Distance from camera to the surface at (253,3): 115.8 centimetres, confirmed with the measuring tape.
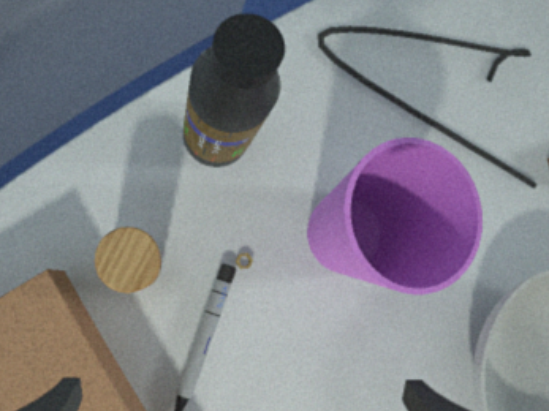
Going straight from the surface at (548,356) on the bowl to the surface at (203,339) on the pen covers 23 centimetres.
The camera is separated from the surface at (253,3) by 115.8 centimetres.
